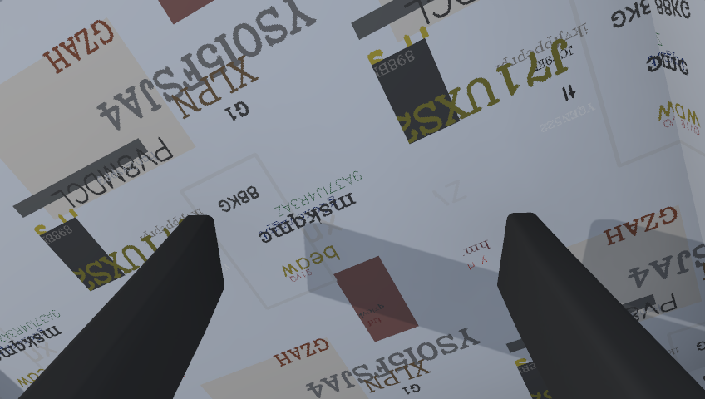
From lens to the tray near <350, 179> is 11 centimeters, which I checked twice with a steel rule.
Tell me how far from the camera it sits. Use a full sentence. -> Relative to the camera, the tray near <350, 179> sits at a depth of 11 centimeters.
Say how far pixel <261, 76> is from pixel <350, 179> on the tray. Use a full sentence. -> The distance from pixel <350, 179> on the tray to pixel <261, 76> is 3 centimeters.
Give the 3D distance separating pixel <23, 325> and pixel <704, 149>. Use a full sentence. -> A straight line from pixel <23, 325> to pixel <704, 149> would be 17.4 centimeters long.
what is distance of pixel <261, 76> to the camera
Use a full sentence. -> The distance from the camera to pixel <261, 76> is 10 centimeters.
